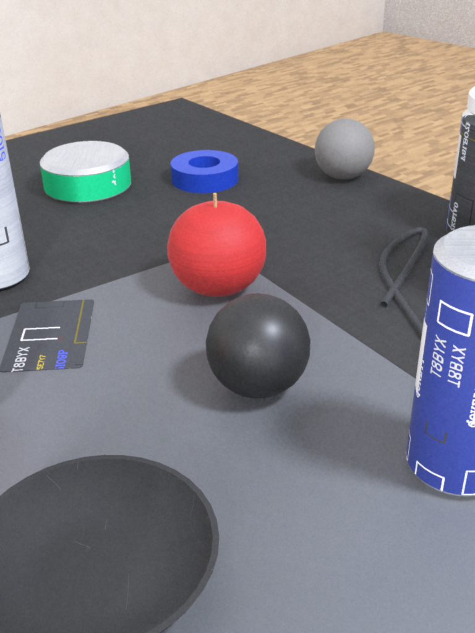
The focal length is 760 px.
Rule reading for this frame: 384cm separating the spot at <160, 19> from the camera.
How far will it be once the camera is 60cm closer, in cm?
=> 324cm
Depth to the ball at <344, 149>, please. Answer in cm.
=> 90cm
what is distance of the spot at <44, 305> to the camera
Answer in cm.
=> 70cm
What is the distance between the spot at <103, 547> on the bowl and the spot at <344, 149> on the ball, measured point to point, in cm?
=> 59cm
